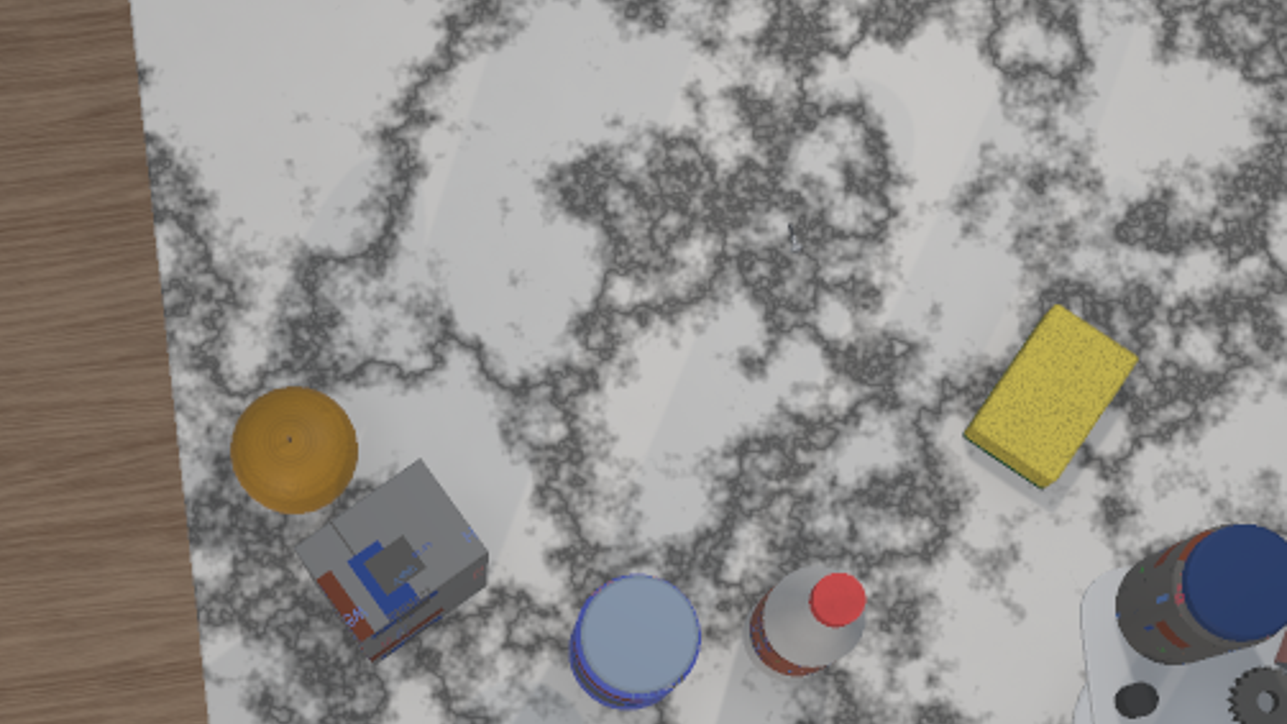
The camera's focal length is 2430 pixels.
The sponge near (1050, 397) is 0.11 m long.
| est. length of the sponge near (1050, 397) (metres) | 0.11 |
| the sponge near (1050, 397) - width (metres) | 0.07 |
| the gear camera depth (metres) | 1.46 |
